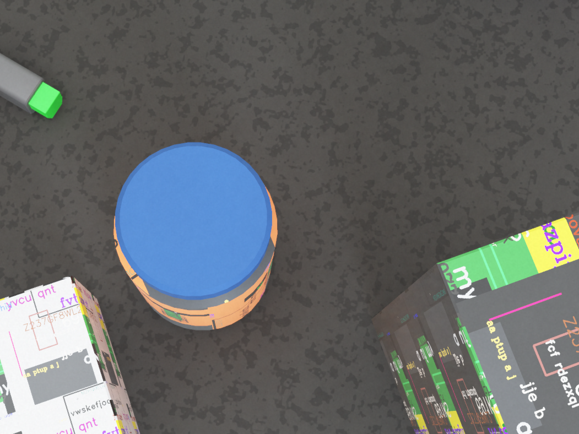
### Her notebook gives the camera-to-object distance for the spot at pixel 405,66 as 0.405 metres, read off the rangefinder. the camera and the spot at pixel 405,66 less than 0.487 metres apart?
Yes

